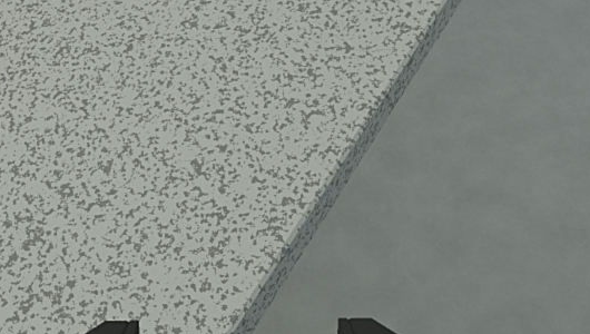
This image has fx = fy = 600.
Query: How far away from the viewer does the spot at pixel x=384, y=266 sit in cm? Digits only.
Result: 101.5
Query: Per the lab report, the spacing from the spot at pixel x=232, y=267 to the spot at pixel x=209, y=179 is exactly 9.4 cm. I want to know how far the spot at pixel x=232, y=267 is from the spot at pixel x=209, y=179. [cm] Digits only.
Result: 9.4
